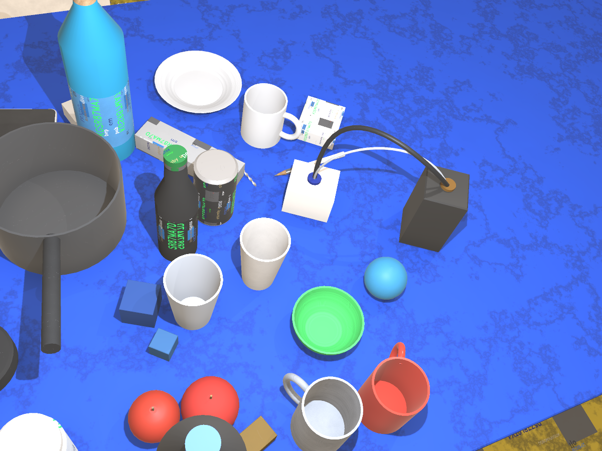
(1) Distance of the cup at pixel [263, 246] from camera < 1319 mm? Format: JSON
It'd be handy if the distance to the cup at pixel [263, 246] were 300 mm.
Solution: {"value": true}
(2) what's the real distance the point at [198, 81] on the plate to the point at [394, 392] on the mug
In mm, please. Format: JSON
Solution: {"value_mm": 663}
